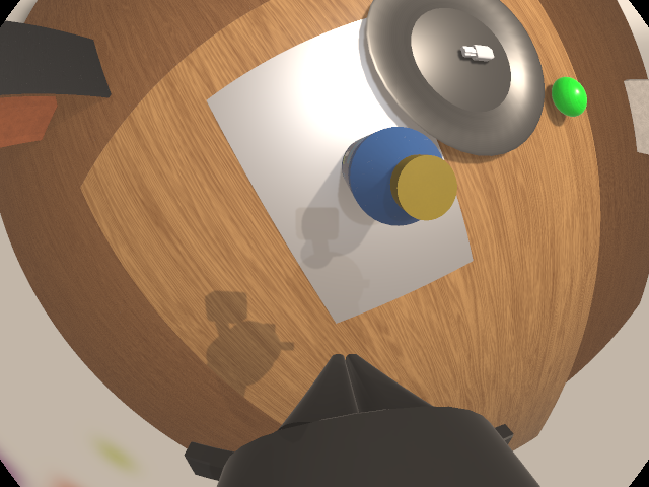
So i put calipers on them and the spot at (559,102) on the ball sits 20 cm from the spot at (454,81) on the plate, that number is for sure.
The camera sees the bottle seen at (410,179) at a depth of 11.7 cm.
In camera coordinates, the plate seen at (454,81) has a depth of 23.3 cm.
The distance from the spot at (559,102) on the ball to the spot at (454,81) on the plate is 20 cm.
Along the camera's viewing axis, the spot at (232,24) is 21.5 cm out.
